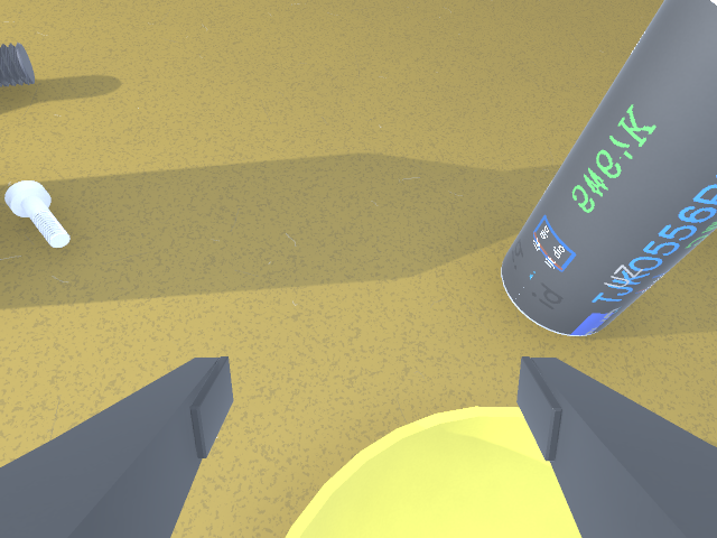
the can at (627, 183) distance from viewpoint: 14.4 cm.
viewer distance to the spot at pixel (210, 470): 15.7 cm.
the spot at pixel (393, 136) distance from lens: 27.1 cm.
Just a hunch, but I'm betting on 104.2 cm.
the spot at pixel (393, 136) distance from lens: 27.1 cm.
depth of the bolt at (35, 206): 19.6 cm.
